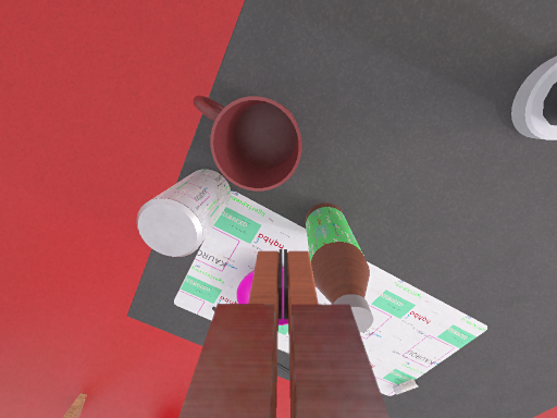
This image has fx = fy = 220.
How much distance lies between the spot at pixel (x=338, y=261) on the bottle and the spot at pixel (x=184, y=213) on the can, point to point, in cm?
approximately 15 cm
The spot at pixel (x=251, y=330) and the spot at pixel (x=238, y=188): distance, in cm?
approximately 26 cm
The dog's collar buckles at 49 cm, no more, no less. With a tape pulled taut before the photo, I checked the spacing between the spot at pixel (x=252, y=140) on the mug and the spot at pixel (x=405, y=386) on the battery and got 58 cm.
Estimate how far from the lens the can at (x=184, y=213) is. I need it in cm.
approximately 21 cm
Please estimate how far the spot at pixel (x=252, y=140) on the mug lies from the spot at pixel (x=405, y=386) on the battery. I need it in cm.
58 cm
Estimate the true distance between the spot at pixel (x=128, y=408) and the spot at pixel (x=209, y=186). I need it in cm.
approximately 278 cm
